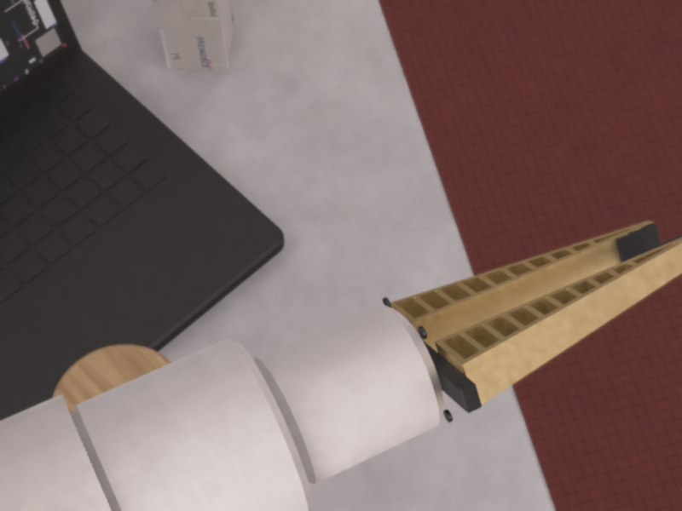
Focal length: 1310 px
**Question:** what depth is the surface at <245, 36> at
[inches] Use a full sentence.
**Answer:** The z-distance from the camera to the surface at <245, 36> is 35.6 inches.

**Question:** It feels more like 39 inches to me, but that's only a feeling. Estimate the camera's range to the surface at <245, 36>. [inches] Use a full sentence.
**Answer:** In camera coordinates, the surface at <245, 36> has a depth of 35.6 inches.

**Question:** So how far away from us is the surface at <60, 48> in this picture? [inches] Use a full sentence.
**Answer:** The camera depth at the surface at <60, 48> is 34.5 inches.

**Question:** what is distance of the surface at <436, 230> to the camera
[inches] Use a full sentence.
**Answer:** The surface at <436, 230> is at a depth of 32.4 inches.

